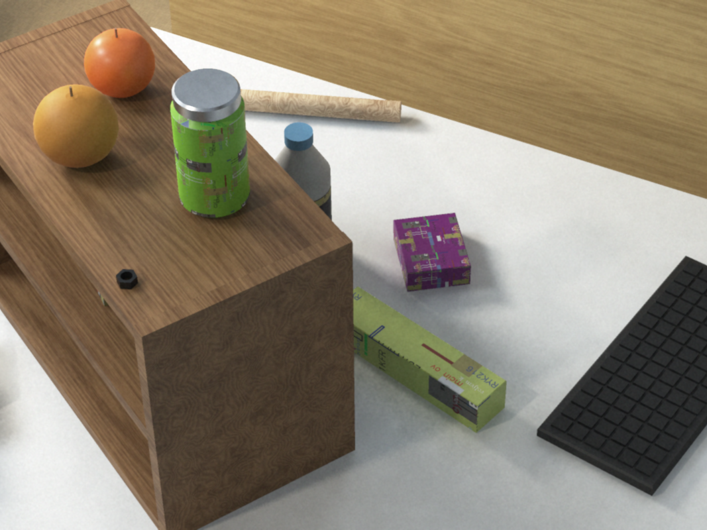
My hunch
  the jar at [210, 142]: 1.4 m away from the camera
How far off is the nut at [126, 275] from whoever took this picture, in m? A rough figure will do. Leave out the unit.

1.6

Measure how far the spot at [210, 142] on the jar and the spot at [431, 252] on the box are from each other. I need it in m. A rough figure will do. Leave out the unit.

0.5

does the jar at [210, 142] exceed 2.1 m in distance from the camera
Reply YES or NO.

NO

